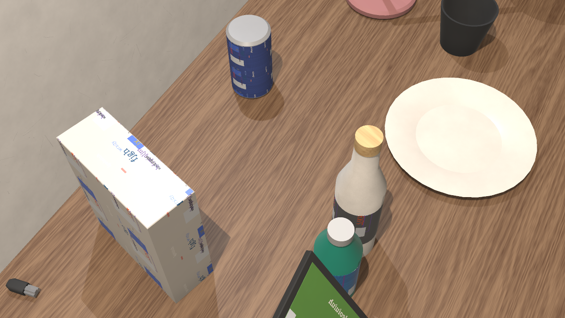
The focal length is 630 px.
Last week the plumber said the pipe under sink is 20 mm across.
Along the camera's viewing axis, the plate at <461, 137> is 940 mm out.
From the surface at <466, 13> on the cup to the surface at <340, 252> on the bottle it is 553 mm.
